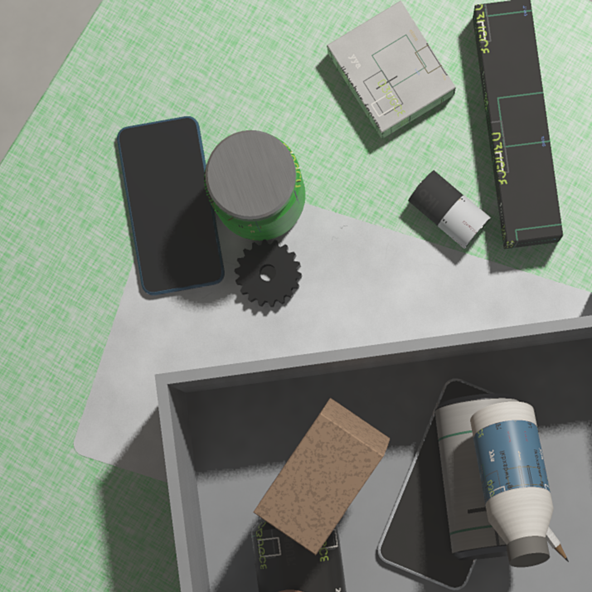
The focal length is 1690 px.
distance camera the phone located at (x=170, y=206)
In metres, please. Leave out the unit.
1.39

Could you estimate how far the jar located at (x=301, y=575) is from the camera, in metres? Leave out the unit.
1.3

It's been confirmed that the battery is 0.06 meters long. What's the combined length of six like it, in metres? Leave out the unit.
0.36

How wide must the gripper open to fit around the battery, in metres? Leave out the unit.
0.03

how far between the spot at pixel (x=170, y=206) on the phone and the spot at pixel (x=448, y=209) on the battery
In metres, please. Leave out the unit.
0.22

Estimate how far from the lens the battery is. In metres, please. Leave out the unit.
1.33

